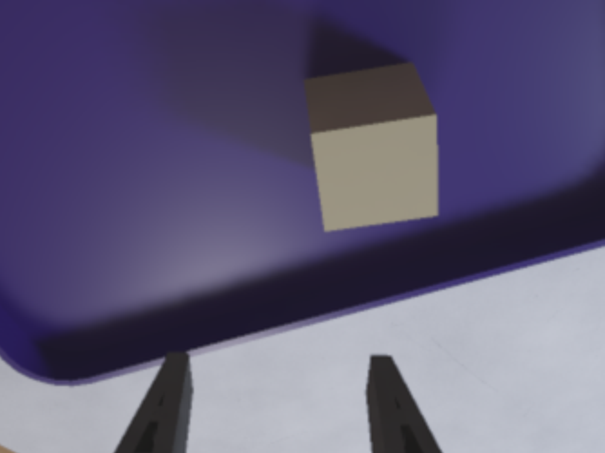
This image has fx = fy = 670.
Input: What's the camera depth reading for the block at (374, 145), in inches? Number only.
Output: 6.4
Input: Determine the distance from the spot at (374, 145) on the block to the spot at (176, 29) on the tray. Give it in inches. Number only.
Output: 2.3
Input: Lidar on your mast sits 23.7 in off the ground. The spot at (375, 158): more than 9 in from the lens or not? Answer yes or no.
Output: No
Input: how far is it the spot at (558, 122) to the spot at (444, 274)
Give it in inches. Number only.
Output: 2.2
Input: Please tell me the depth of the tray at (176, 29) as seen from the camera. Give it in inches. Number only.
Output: 6.7
